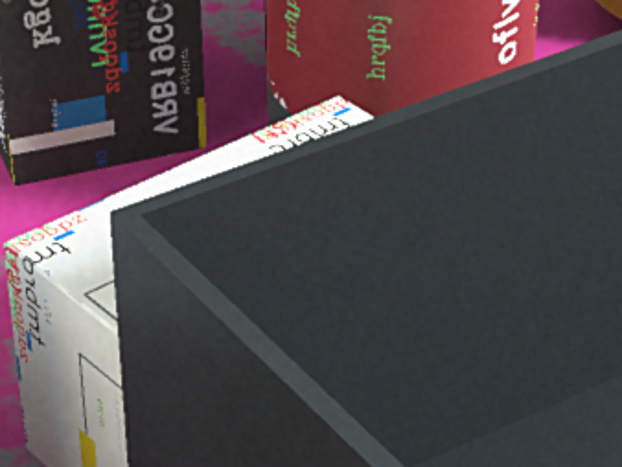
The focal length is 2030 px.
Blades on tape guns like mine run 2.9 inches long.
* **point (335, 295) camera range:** 20.6 inches
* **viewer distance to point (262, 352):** 16.9 inches
